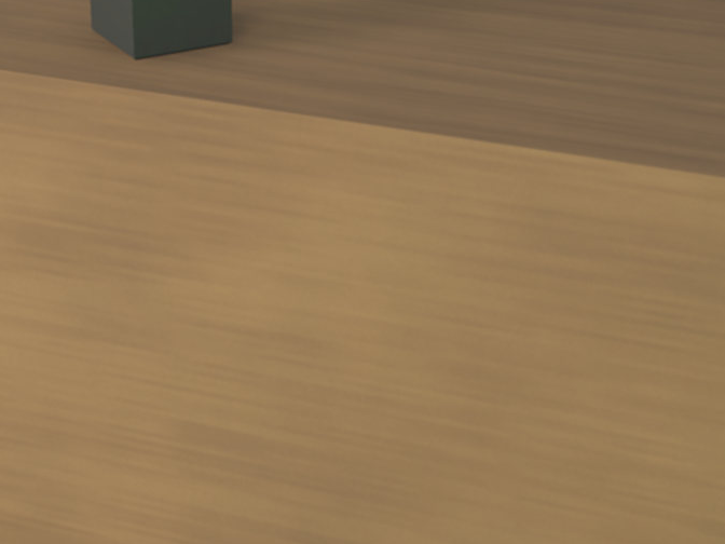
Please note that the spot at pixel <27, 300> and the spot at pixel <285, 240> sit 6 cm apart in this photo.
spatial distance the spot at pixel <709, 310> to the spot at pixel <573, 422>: 3 cm
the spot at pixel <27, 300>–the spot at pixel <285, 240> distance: 6 cm
